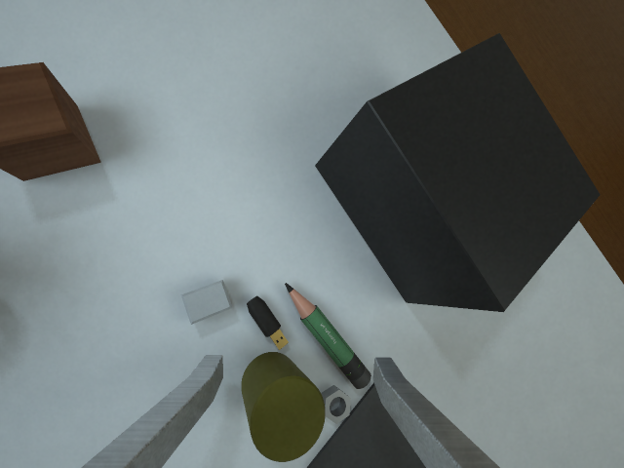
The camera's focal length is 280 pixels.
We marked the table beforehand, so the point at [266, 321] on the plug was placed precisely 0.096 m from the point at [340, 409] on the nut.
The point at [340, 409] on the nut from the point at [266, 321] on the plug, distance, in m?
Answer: From what you told me, 0.096 m.
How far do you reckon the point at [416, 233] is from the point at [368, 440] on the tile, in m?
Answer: 0.176 m
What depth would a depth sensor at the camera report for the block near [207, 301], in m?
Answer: The camera is 0.194 m from the block near [207, 301].
